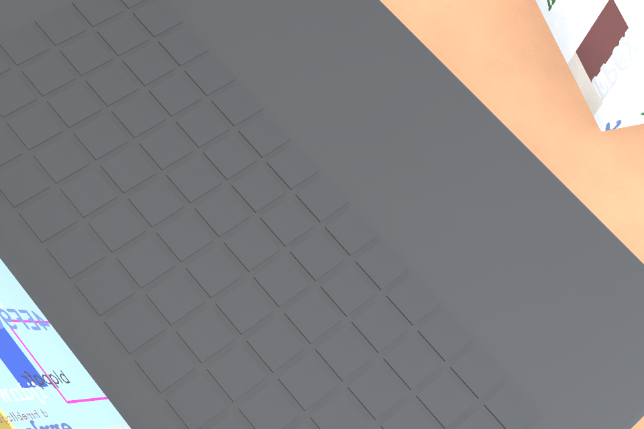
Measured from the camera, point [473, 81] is 18.6 in away.
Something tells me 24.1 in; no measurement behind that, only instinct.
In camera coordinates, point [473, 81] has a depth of 18.6 in.
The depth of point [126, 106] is 16.4 in.
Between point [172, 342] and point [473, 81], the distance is 7.8 in.
